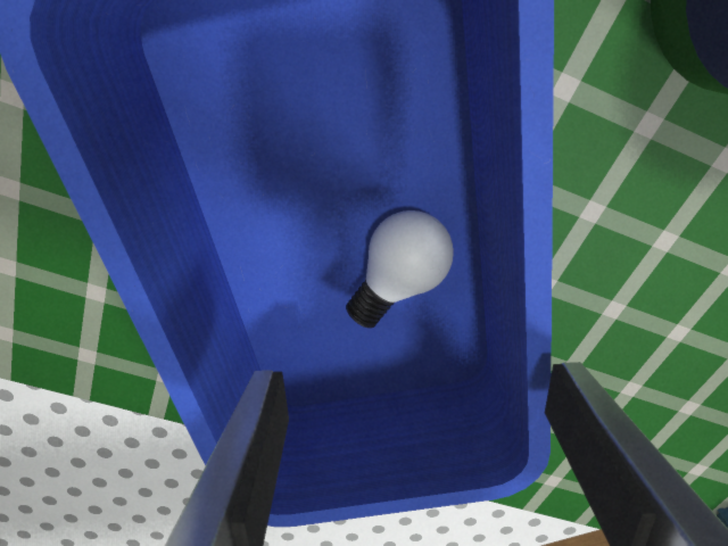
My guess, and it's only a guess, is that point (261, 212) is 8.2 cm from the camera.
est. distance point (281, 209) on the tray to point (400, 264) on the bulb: 4.3 cm
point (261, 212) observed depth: 14.4 cm
